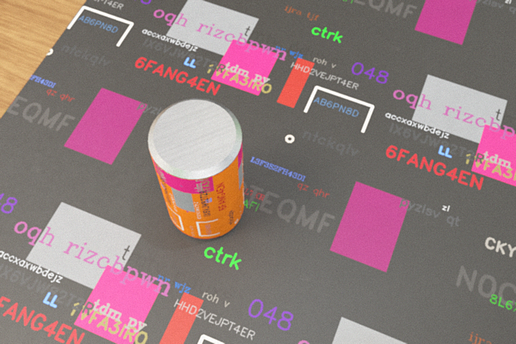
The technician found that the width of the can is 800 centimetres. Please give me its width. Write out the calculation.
800 centimetres can't be right, so I'll go by the picture.
Distance from the camera ~ 43.1 cm
Edges: (155, 170), (242, 167)
Apparent size = sqrt((242 - 155)**2 + (170 - 167)**2) = 87 px
Focal length ~ 600 px
Actual size = distance from the camera * apparent size / focal length = 43.1 * 87 / 600 = 6.2 cm
